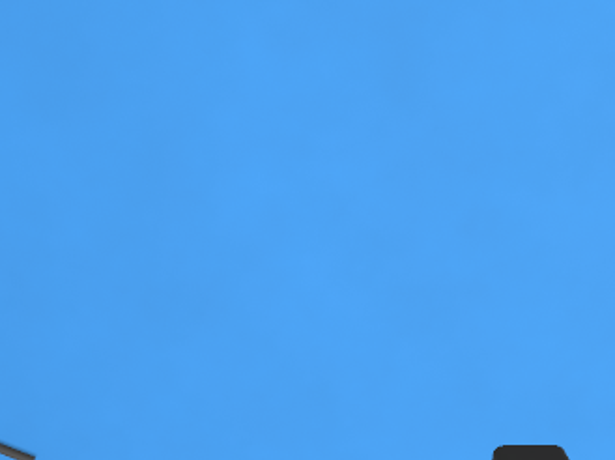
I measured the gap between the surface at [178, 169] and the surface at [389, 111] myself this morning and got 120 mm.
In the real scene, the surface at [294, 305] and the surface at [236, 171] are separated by 90 mm, point to point.
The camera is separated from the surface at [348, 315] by 447 mm.
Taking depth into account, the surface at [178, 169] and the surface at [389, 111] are 120 mm apart.
